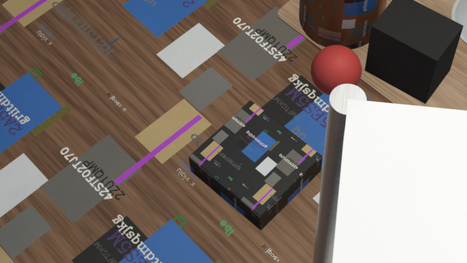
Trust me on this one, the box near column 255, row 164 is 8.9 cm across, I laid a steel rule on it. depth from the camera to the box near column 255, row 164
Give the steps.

Real size ≈ 8.9 cm (from the question)
Edges: (217, 130), (295, 196)
Size in the image = sqrt((295 - 217)^2 + (196 - 130)^2) = 102 px
Focal length ≈ 900 px
Depth = focal length * real size / size in the image = 900 * 8.9 / 102 = 78.5 cm
